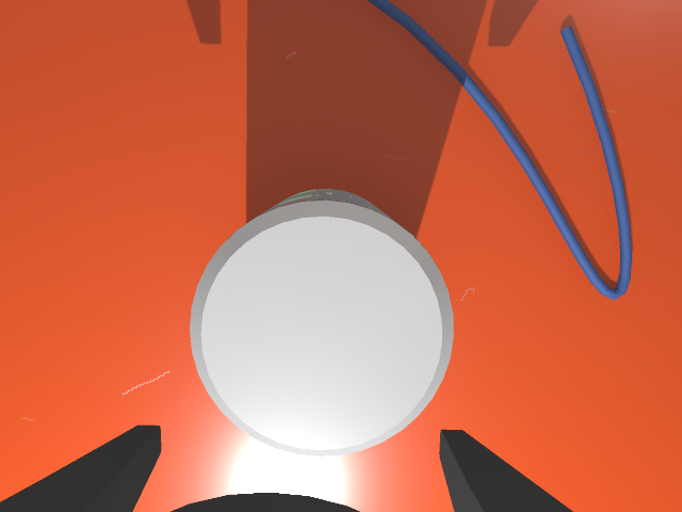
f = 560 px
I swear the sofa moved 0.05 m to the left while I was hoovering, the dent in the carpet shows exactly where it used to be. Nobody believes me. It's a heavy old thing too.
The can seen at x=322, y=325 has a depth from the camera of 0.153 m.
